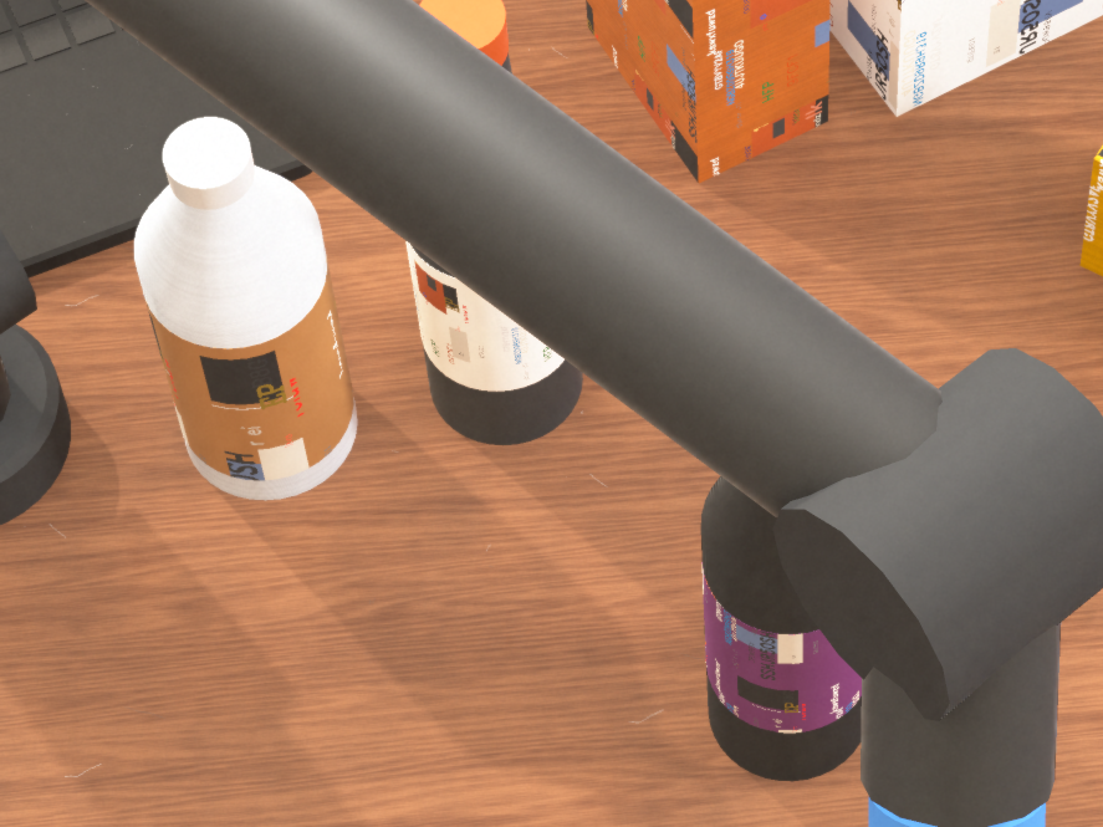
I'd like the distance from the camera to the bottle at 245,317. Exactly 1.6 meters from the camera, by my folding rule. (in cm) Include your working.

Depth ≈ 160.0 cm (given)
So the depth is 160.0 cm.
